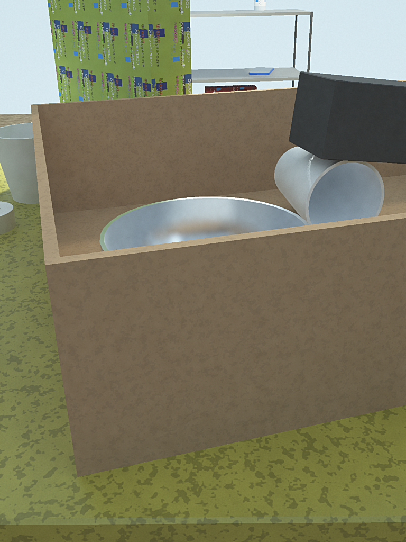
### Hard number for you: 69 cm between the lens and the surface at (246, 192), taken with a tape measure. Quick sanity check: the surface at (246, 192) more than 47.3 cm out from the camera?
yep

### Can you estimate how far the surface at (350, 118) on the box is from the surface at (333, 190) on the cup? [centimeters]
12.5 cm

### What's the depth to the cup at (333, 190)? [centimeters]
60.7 cm

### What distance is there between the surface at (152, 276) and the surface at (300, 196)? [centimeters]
30.9 cm

